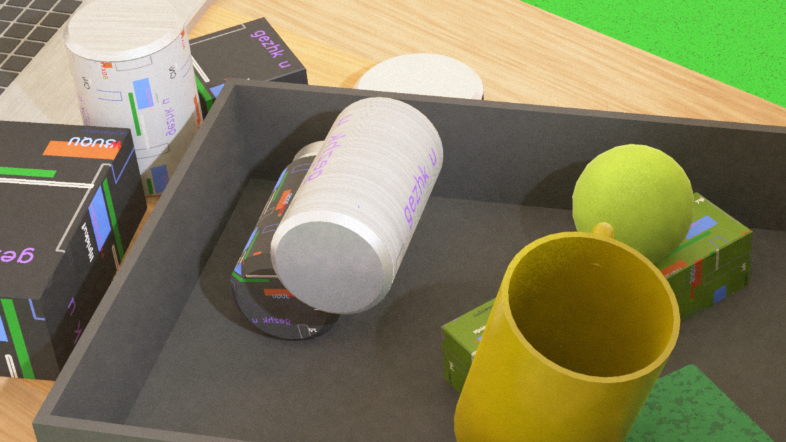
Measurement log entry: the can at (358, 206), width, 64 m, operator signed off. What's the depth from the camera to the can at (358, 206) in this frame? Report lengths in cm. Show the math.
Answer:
64 m can't be right, so I'll go by the picture.
True span ≈ 6.4 cm
Edges: (302, 181), (414, 229)
Span in the image = √((414 - 302)² + (229 - 181)²) = 122 px
Focal length ≈ 1750 px
Distance from the camera = focal length × true span / span in the image = 1750 × 6.4 / 122 = 91.8 cm
